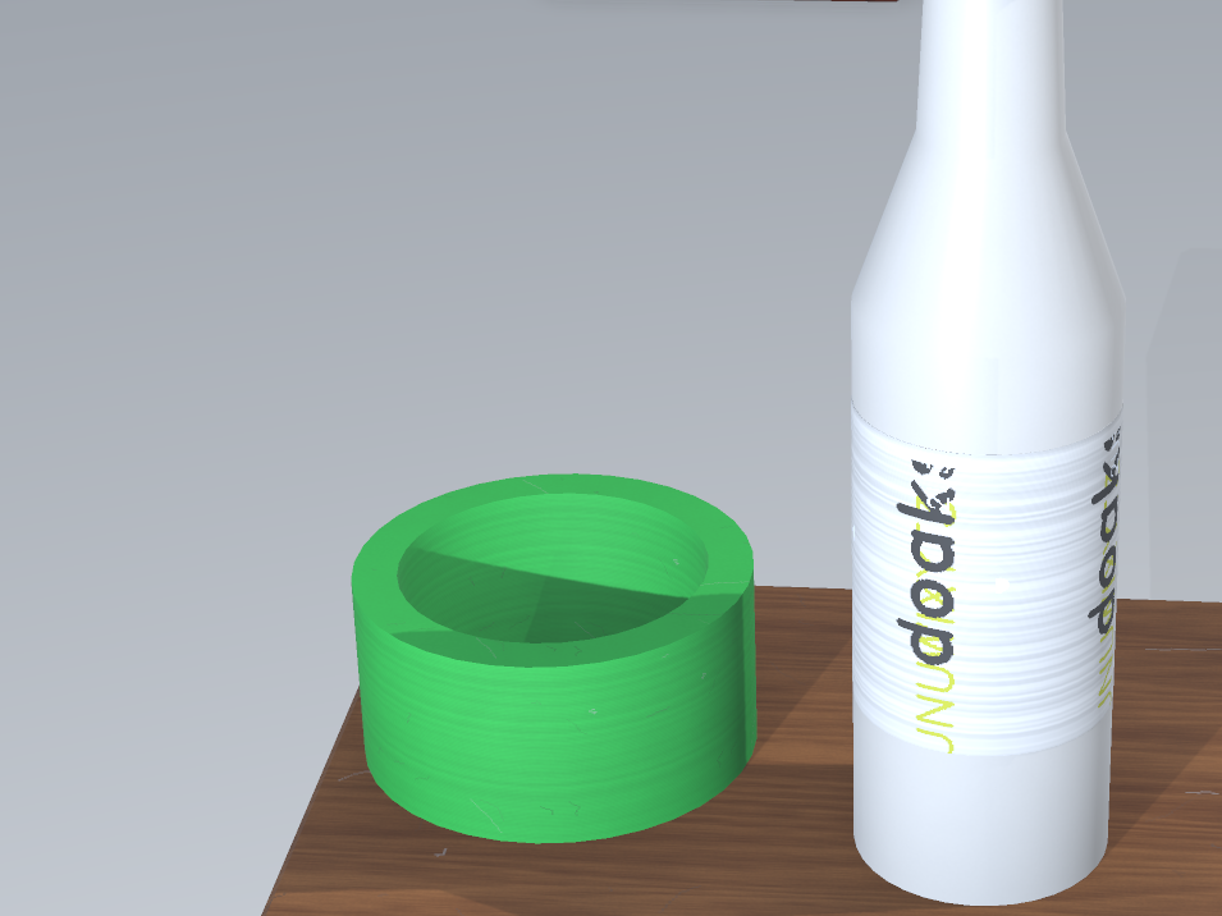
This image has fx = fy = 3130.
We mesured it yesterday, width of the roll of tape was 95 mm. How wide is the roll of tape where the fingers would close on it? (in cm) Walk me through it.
Actual size = 9.5 cm, as given
There's nothing to calculate: the width is 9.5 cm.
